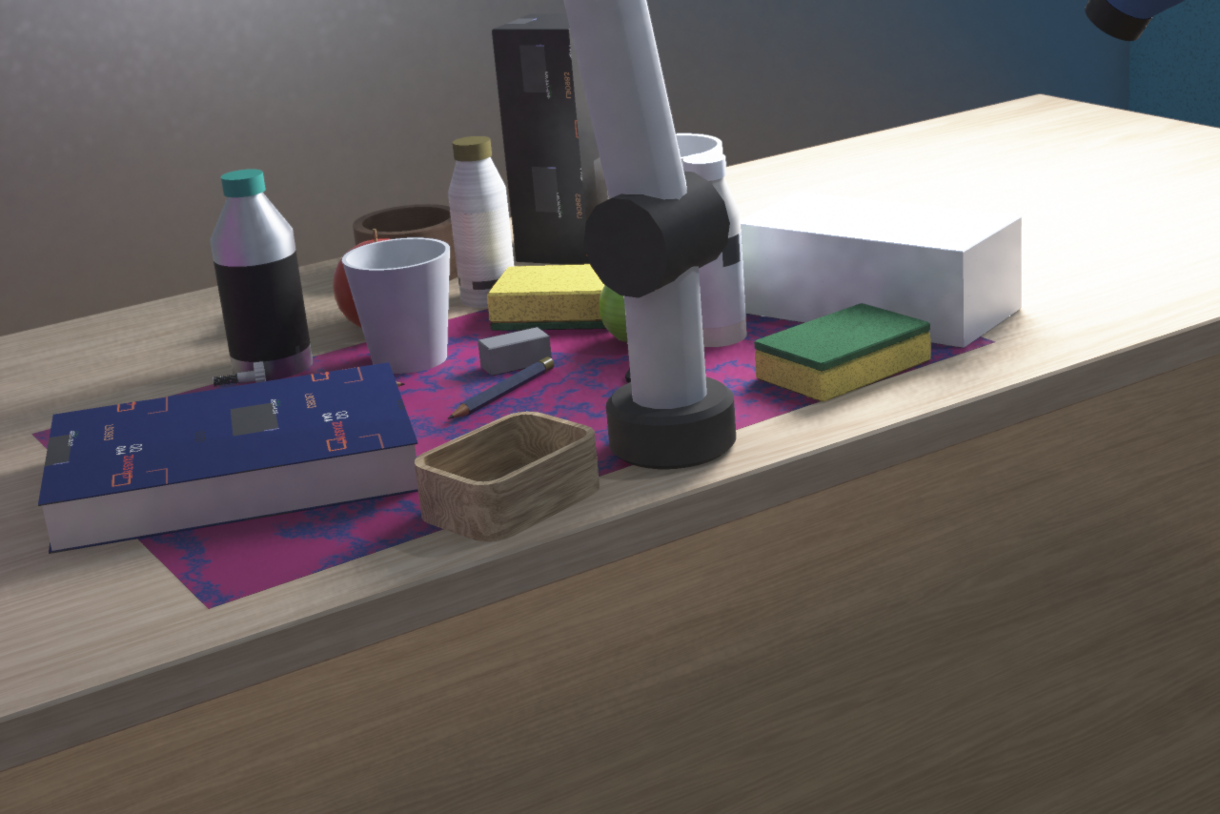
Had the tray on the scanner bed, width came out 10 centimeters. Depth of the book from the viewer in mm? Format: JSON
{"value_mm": 971}
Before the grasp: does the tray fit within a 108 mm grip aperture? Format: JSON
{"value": true}
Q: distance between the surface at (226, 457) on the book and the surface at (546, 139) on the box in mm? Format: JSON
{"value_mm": 447}
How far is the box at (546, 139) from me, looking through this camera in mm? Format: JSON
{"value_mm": 1320}
